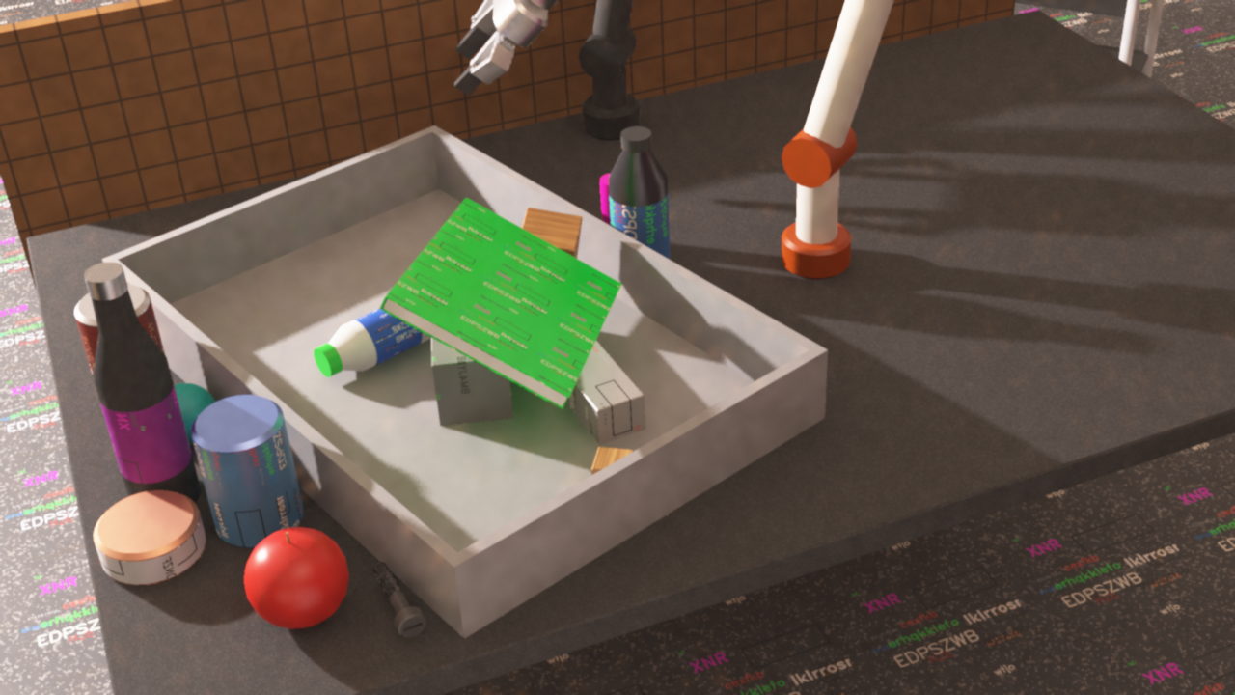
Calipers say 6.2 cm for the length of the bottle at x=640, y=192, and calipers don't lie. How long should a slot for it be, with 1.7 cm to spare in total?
7.9 cm.
